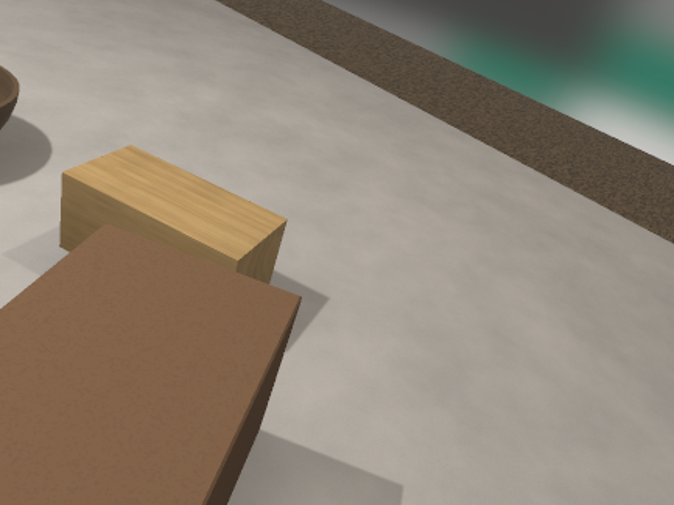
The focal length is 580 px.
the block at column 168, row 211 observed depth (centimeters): 28
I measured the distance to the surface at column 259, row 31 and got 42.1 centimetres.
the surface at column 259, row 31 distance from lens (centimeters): 42.1
